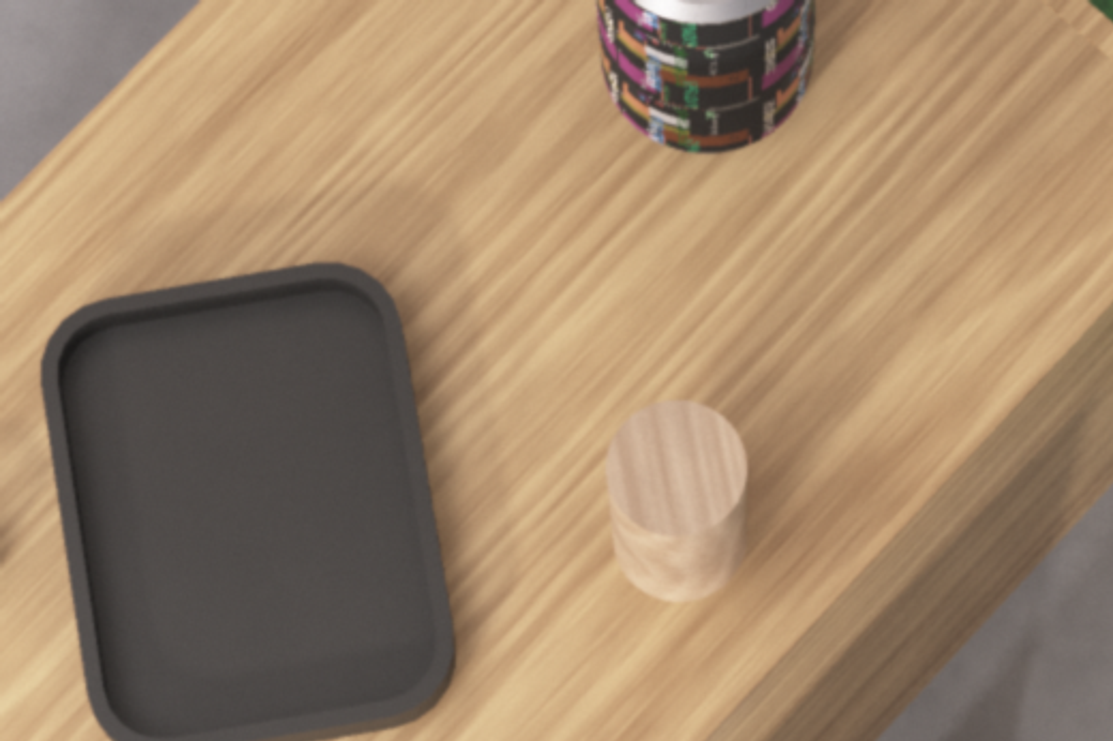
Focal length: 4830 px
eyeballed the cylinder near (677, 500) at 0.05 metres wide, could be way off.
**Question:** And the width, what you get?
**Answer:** about 0.04 metres

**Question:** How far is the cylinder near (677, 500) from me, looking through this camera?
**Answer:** about 1.39 metres

